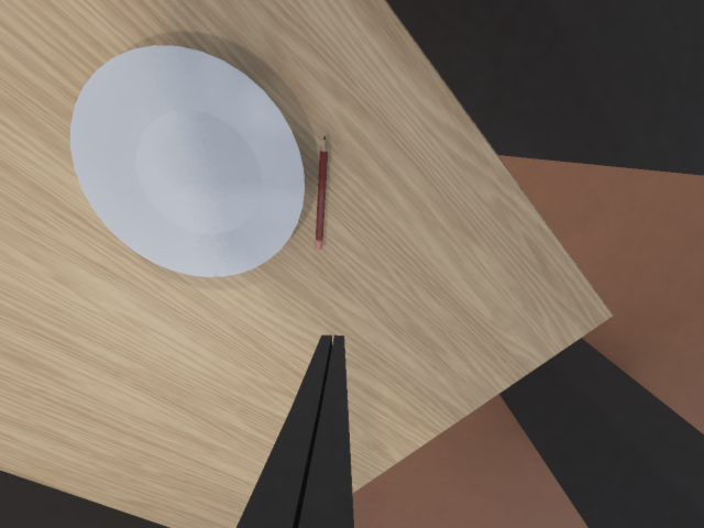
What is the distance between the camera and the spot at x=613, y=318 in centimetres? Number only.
154.7
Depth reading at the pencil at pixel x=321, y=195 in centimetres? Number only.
31
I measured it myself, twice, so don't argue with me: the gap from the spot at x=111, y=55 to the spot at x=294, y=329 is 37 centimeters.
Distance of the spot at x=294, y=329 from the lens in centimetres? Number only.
42.7
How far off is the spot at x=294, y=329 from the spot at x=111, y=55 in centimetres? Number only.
37
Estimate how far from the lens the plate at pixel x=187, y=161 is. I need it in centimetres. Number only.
31.9
